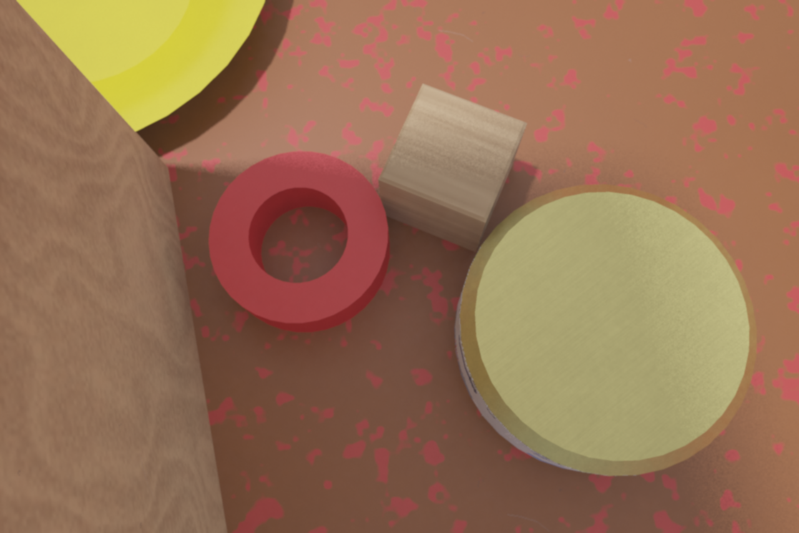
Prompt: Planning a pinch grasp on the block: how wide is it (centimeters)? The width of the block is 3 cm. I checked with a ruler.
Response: 3 cm

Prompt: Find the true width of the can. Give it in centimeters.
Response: approximately 7.1 cm

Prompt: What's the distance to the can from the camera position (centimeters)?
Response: approximately 16.3 cm

